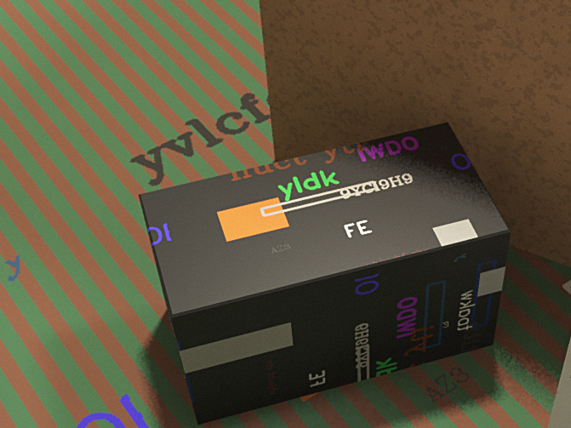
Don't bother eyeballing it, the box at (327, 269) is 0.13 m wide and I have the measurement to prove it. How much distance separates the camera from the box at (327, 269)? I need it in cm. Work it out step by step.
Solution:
True size = 13.0 cm, as given
Edges: (168, 309), (503, 221)
Size in the image = sqrt((503 - 168)^2 + (309 - 221)^2) = 346 px
Focal length: about 1020 px
Depth = focal length * true size / size in the image = 1020 * 13.0 / 346 = 38.3 cm
